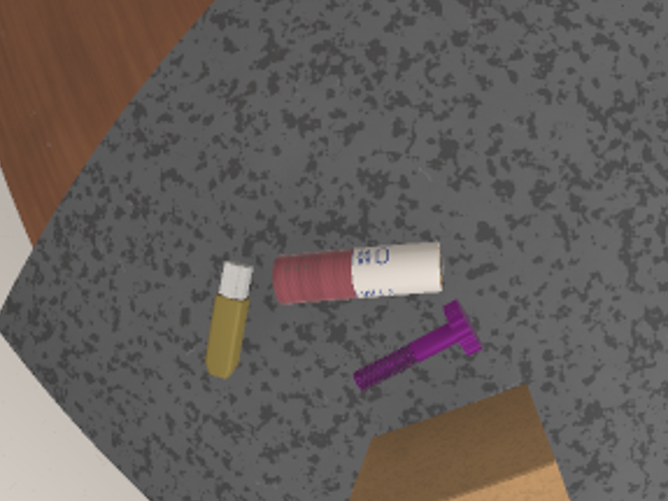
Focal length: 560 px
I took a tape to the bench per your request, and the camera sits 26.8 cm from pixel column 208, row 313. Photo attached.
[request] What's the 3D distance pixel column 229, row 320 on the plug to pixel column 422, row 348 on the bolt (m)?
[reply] Straight line: 0.088 m.
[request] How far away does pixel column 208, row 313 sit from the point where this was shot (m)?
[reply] According to the information above, 0.268 m.
